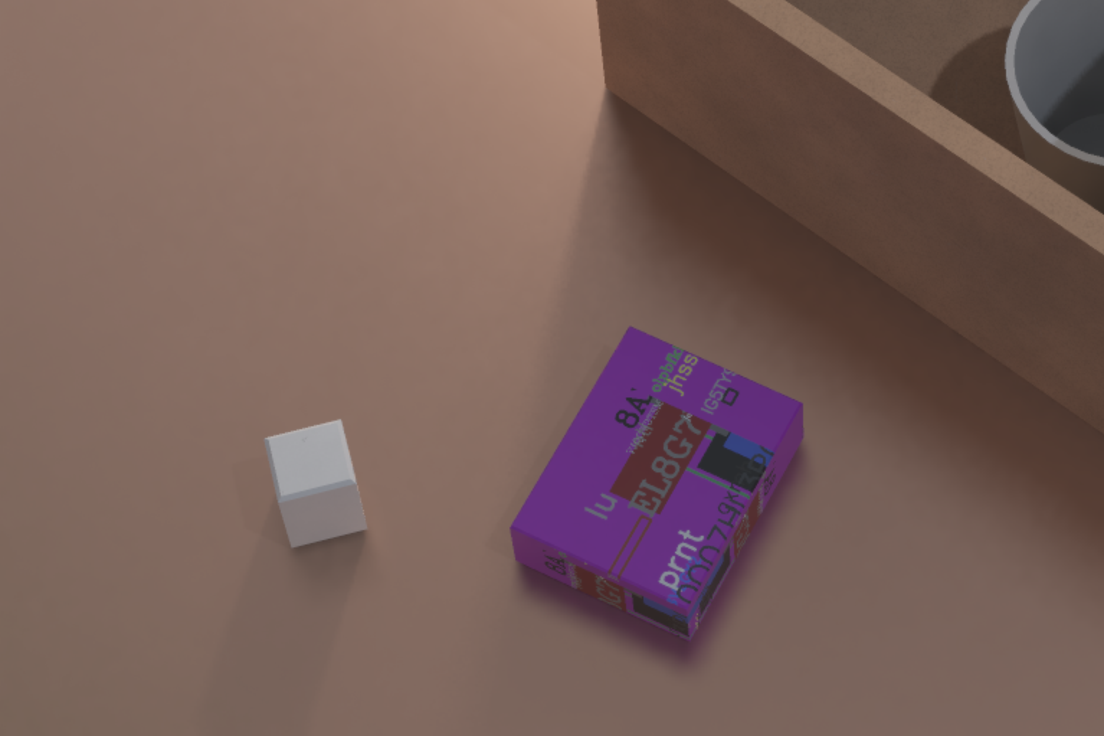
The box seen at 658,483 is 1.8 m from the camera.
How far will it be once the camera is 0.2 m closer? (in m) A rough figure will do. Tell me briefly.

It works out to 1.6 m.

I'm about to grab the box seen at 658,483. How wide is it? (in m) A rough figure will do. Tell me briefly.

0.1 m wide.

